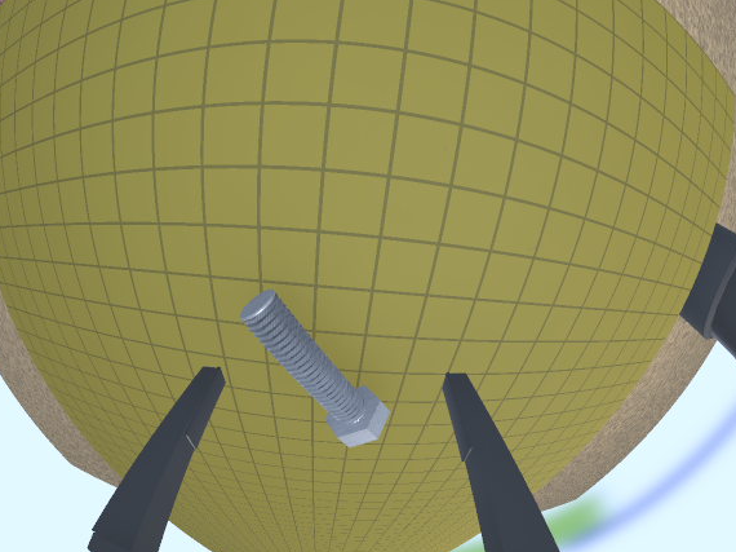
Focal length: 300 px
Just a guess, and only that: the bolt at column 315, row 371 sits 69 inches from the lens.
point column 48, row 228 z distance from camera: 3 inches.
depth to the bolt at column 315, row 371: 4 inches.
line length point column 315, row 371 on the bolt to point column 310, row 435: 3 inches.
